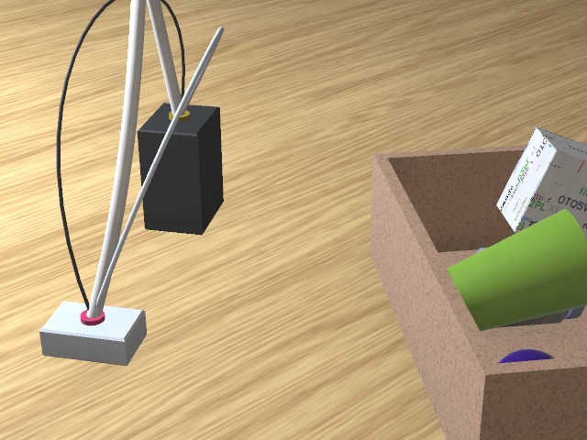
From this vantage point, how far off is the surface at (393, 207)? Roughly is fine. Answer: It's roughly 102cm from the lens.
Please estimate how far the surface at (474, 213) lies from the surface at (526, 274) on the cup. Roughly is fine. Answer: My estimate is 30cm.
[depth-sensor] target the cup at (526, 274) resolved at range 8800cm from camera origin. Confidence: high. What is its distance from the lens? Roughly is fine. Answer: About 84cm, going by the photo. Is 8800cm a typo?
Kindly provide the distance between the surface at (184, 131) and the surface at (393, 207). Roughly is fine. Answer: Estimated: 26cm.
